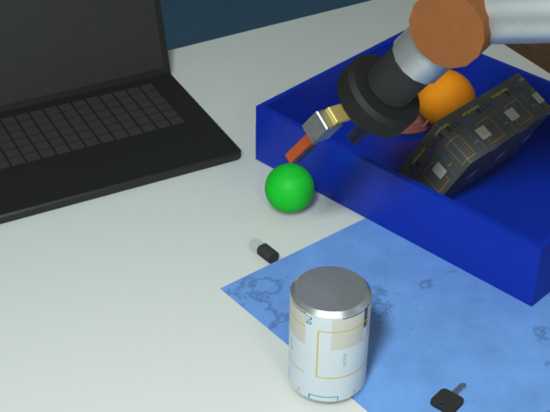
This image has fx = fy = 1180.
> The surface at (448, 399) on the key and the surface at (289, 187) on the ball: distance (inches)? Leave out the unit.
12.9
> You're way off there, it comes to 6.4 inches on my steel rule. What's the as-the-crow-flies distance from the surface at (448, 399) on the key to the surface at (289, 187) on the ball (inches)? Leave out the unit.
6.4
